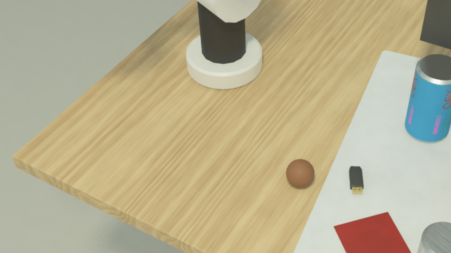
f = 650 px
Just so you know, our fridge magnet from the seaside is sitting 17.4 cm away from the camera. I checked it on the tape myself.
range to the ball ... 88.7 cm
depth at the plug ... 90.8 cm
